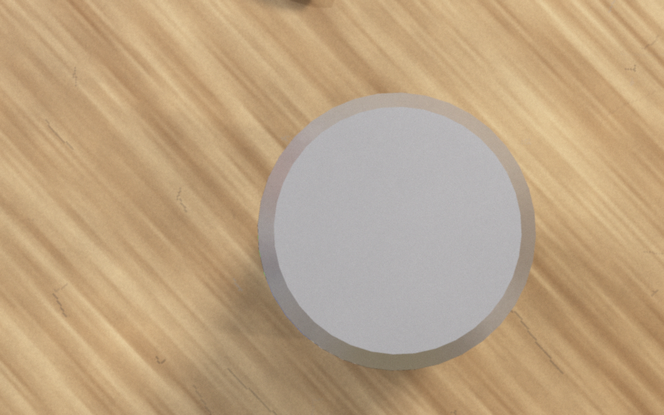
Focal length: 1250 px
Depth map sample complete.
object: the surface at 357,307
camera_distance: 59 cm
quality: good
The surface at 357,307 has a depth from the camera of 59 cm.
